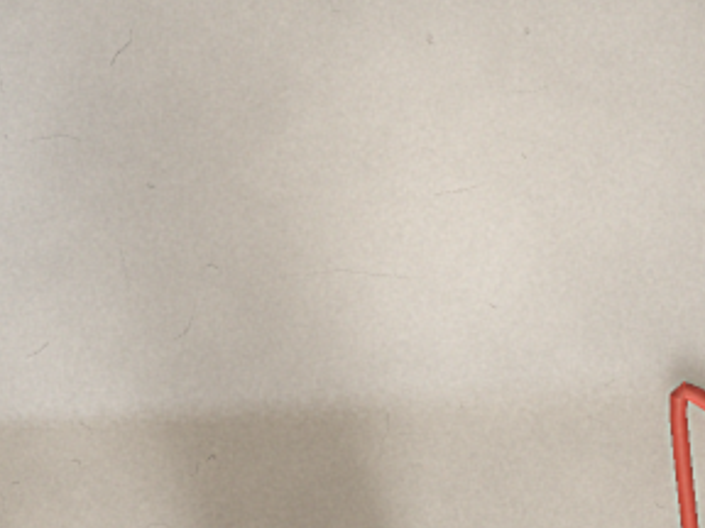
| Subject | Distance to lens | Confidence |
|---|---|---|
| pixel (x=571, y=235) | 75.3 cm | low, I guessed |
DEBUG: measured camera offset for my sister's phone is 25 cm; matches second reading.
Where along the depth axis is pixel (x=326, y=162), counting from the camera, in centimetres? Approx. 38 cm.
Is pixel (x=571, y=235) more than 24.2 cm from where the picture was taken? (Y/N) Y.
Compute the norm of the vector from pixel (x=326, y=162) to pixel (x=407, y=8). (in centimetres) Approx. 4.6 cm.
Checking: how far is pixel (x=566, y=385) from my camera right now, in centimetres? Approx. 38.6 cm.
